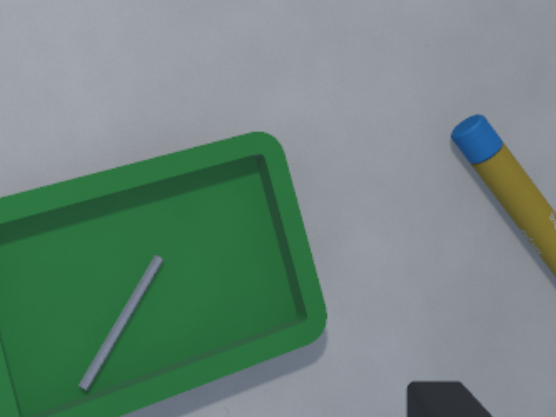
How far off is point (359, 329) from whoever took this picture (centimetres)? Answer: 27.9 cm
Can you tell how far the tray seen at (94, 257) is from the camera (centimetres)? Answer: 23.9 cm
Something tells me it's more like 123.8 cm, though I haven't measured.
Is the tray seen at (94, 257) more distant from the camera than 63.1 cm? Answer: no
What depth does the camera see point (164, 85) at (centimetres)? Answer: 25.2 cm
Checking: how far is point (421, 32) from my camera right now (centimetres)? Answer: 29.4 cm
